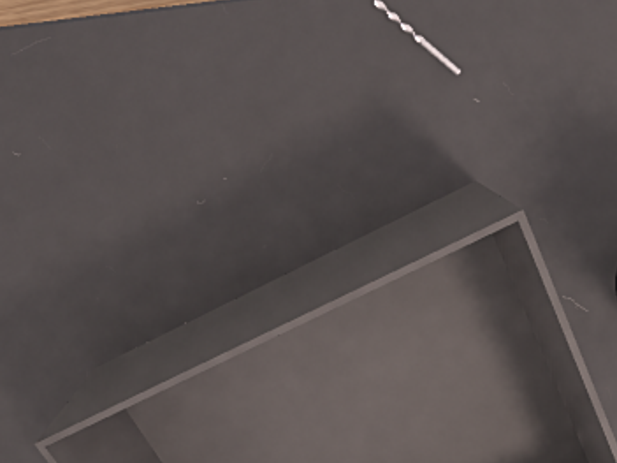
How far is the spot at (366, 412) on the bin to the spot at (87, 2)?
0.922m
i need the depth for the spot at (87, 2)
1.069m
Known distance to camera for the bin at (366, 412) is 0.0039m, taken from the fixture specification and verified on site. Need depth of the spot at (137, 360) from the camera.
0.346m
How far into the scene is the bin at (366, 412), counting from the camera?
It looks closer to 0.378m, so I'd double-check that 0.0039m.
